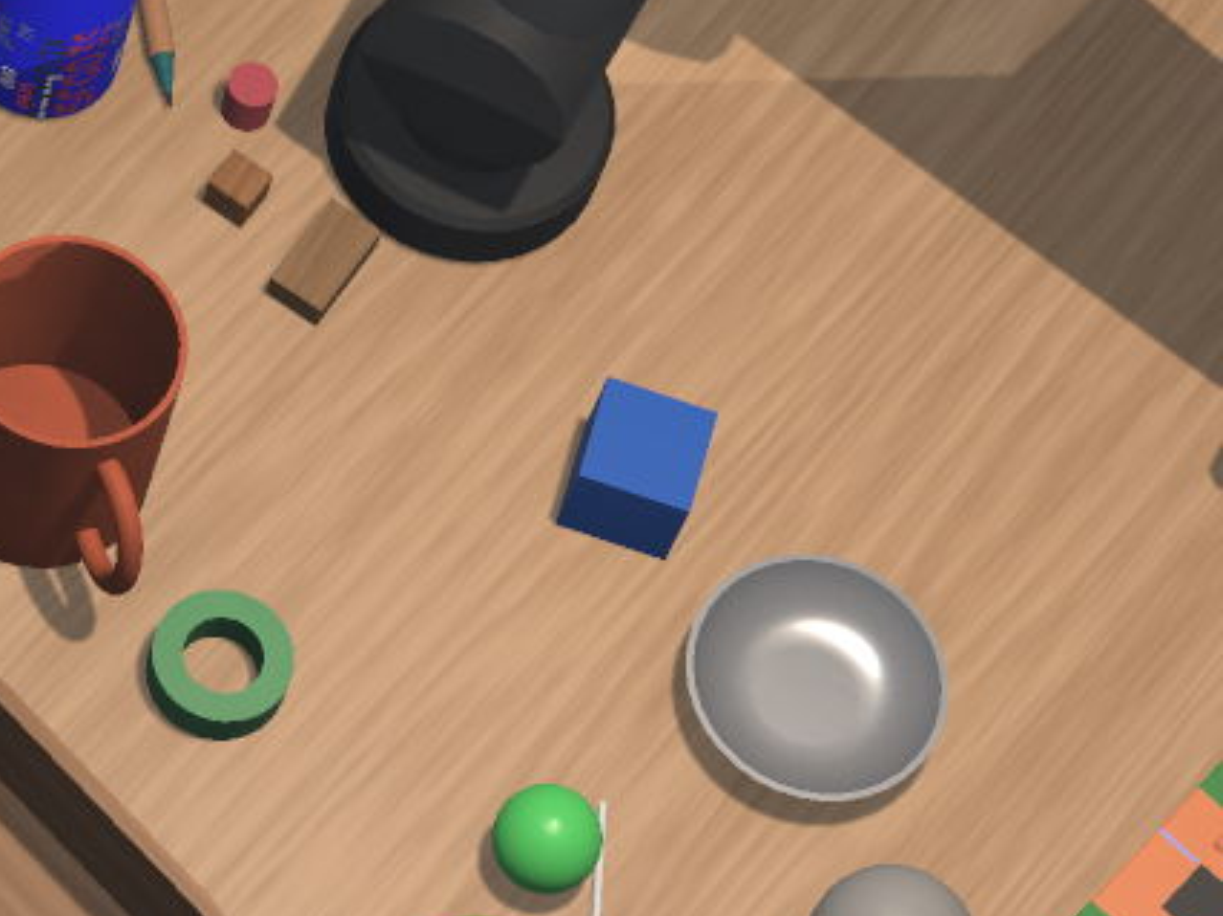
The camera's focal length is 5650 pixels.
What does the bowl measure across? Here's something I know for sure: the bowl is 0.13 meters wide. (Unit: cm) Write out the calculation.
Actual span = 13.0 cm (your figure)
There's nothing to calculate: the width is 13.0 cm.
